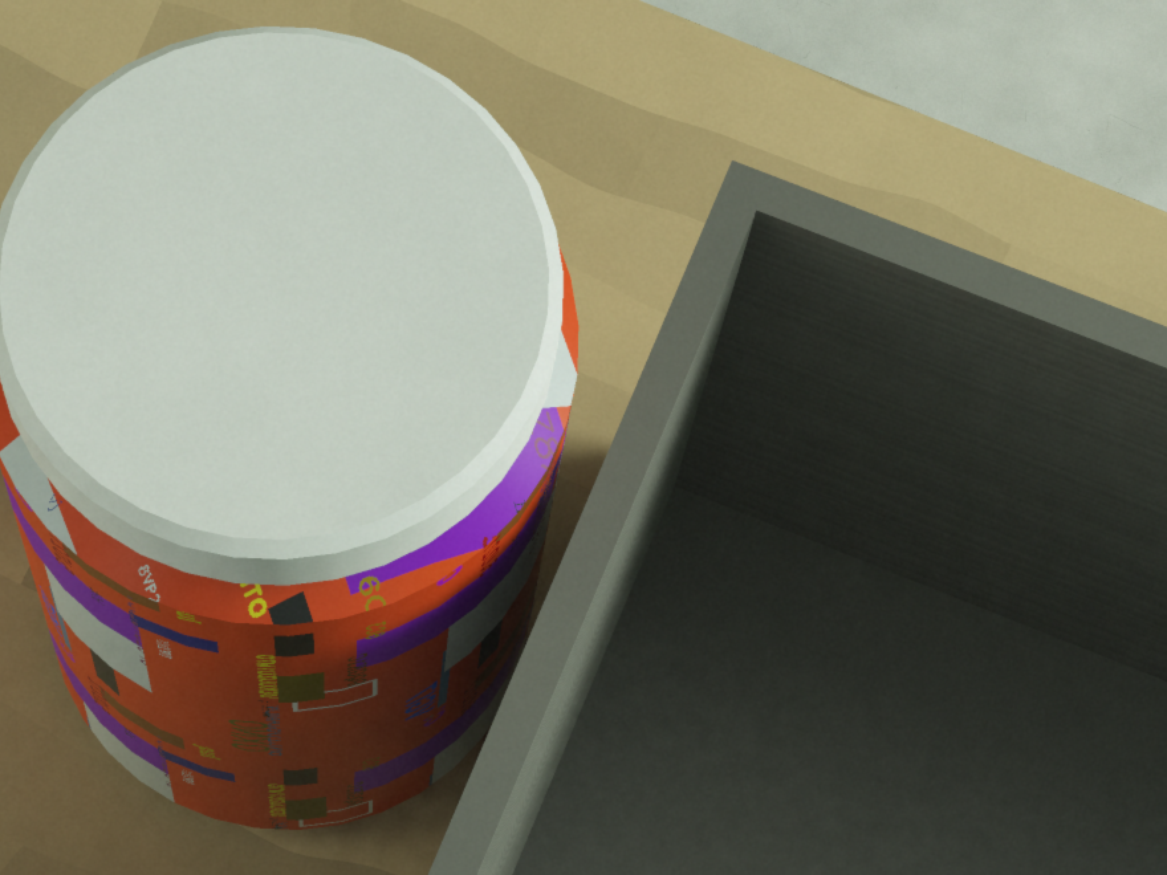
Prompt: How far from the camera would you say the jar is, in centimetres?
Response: 41.3cm

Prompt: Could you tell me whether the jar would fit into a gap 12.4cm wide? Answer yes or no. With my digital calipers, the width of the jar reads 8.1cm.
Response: yes

